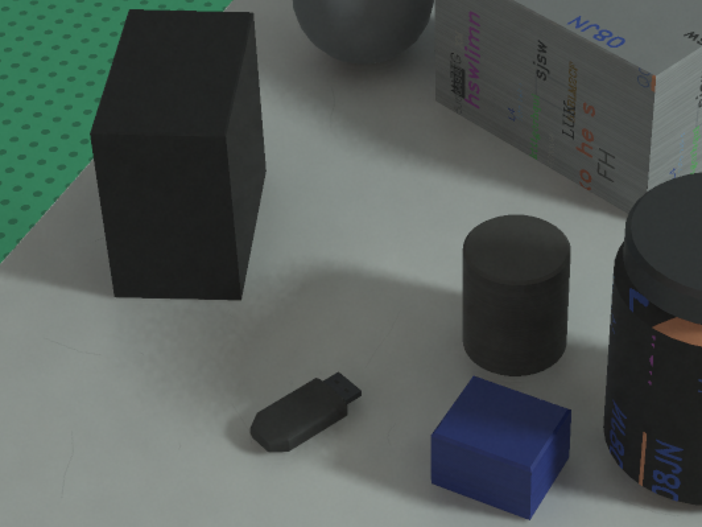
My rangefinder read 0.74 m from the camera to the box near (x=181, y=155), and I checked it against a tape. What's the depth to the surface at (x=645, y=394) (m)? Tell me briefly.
That's 0.67 m.
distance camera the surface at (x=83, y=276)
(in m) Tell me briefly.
0.8 m from the camera.
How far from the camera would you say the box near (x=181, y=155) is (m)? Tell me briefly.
It's 0.74 m away.
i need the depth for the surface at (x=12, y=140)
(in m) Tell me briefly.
2.3 m.
